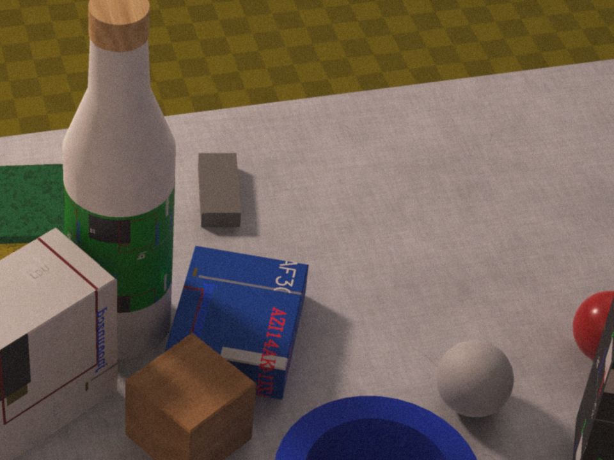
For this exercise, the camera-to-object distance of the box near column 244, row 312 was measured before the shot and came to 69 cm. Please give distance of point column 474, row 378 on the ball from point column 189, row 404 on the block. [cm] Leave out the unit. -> 11.6
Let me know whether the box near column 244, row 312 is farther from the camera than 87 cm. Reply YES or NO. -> NO
